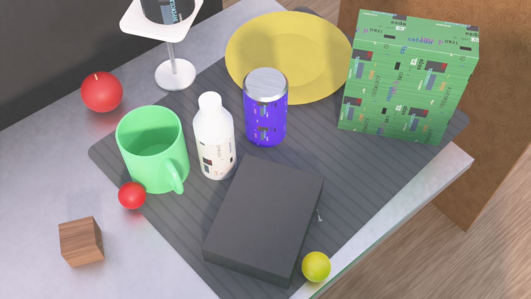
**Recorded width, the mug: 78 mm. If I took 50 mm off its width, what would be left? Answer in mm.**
That comes to 28 mm.

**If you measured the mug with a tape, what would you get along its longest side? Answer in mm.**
116 mm end to end.

